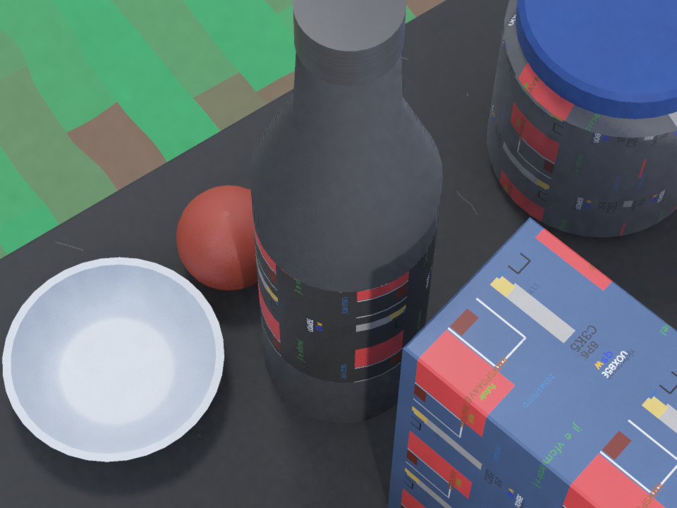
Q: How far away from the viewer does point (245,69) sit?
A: Approximately 176.4 cm
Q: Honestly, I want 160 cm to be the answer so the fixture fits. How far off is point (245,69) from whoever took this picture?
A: Approximately 176.4 cm
